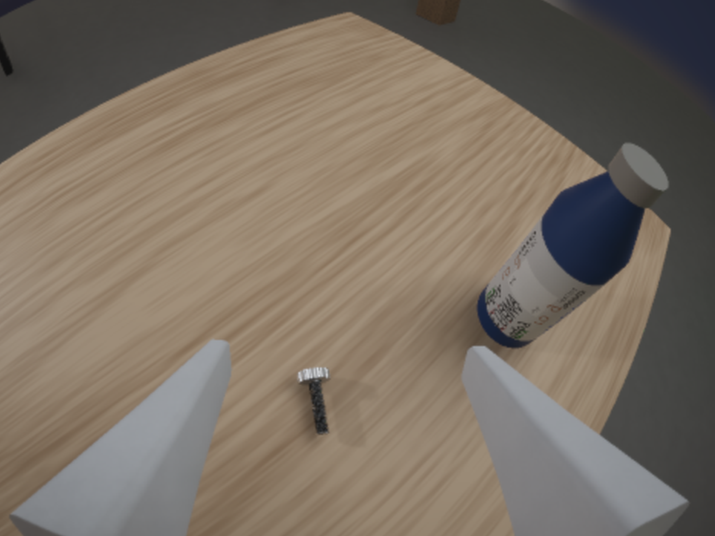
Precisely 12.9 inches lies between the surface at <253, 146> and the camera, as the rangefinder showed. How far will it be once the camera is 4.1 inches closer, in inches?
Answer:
8.8 inches
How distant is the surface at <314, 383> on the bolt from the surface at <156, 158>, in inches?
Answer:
9.6 inches
